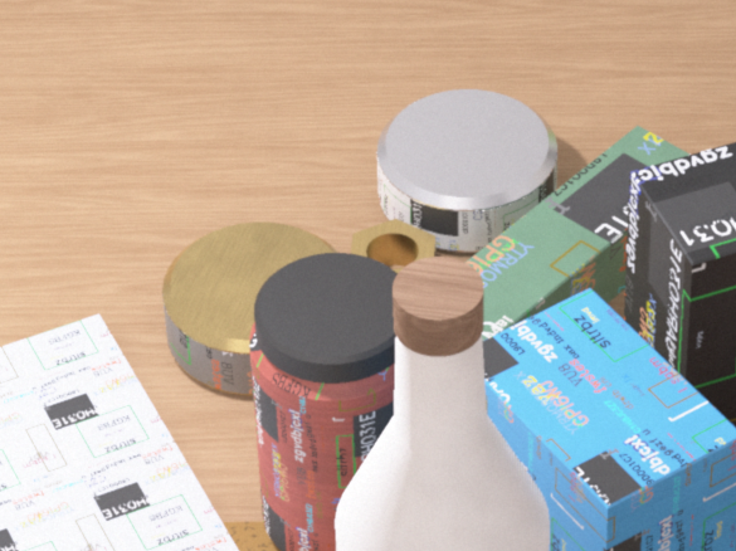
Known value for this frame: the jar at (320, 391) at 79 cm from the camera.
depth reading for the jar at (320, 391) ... 79 cm.
